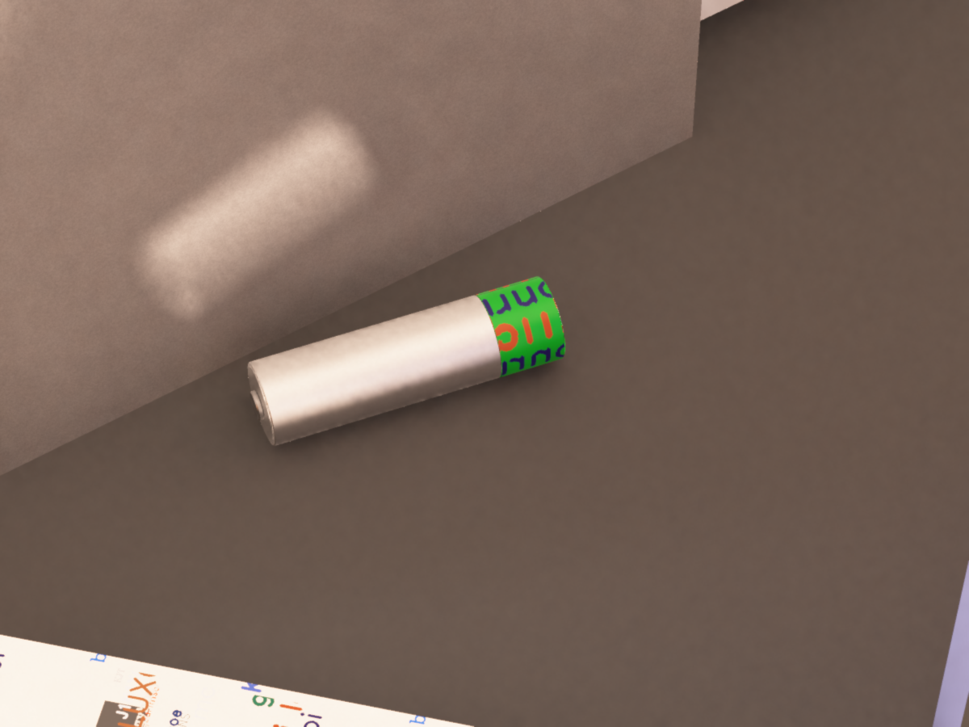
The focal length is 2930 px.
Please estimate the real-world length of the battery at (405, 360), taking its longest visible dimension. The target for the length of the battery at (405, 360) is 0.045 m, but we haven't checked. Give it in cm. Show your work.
Distance ≈ 61.1 cm
Edges: (253, 406), (558, 314)
Apparent span = √((558 - 253)² + (406 - 314)²) = 319 px
True span = distance × apparent span / focal length = 61.1 × 319 / 2930 = 6.7 cm
